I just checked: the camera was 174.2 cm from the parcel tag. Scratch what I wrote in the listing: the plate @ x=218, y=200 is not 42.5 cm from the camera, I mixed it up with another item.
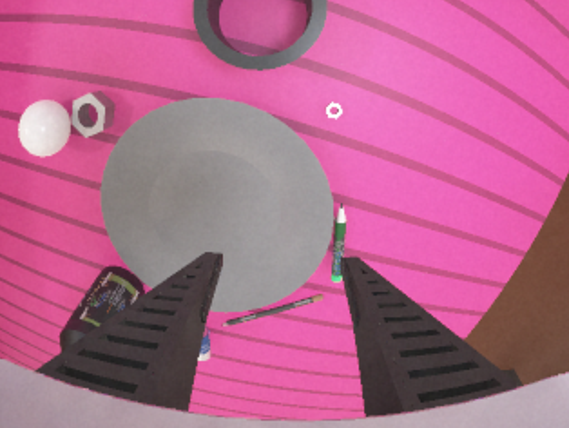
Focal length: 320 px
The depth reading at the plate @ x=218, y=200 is 30.7 cm.
